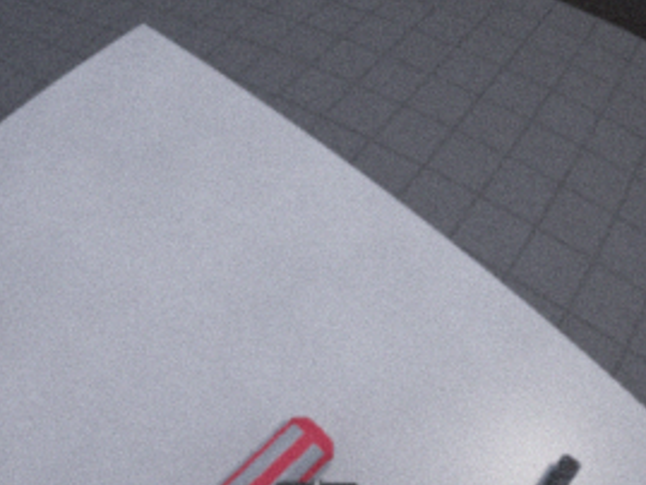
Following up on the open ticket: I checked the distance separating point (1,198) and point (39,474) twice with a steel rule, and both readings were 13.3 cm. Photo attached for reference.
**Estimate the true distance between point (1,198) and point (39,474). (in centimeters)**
13.3 cm

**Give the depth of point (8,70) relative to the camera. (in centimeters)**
29.5 cm

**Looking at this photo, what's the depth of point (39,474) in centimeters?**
17.1 cm

